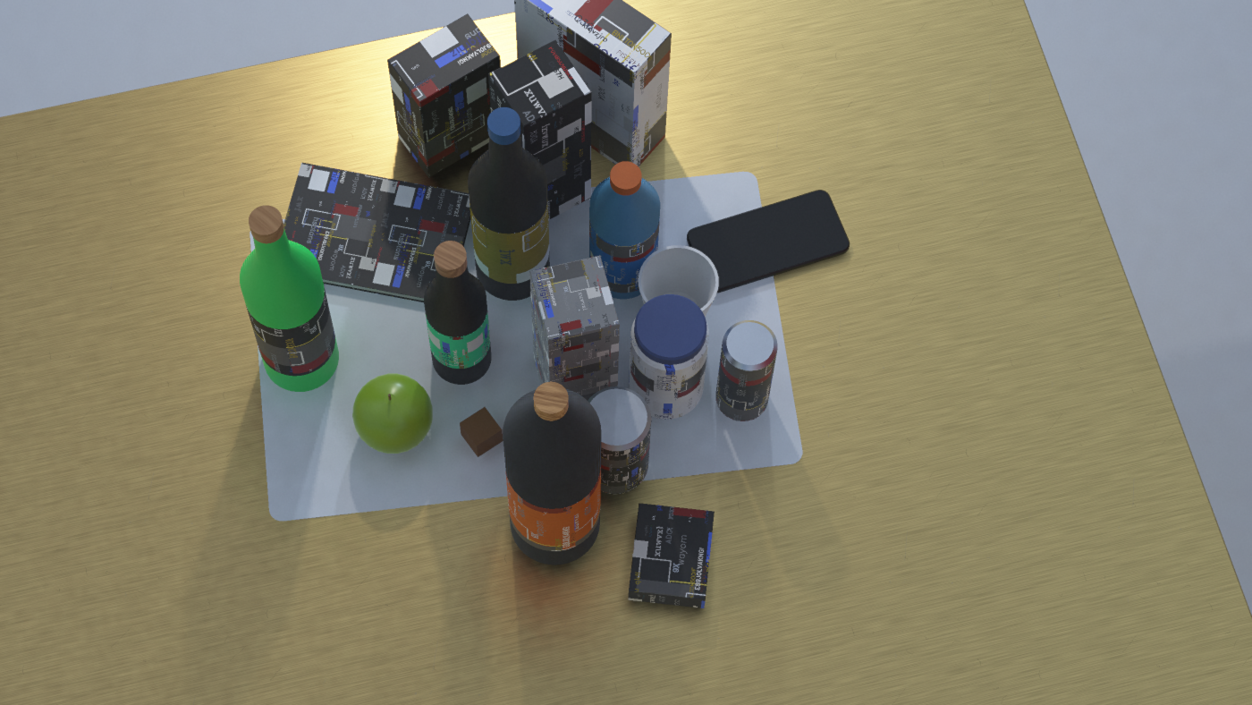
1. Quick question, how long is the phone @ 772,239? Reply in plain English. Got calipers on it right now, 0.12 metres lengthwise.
According to the information above, 0.12 metres.
